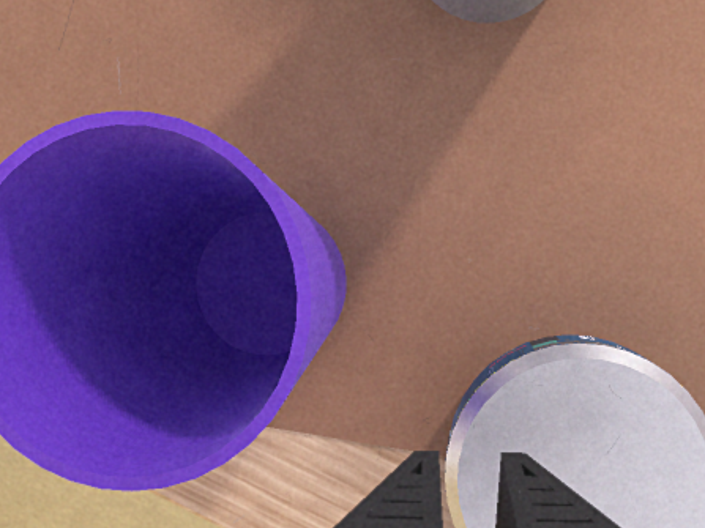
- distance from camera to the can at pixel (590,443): 22.7 cm.
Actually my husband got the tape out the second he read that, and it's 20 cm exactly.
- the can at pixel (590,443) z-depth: 20 cm.
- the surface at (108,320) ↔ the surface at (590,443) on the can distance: 13.1 cm.
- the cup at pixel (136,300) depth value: 21.2 cm.
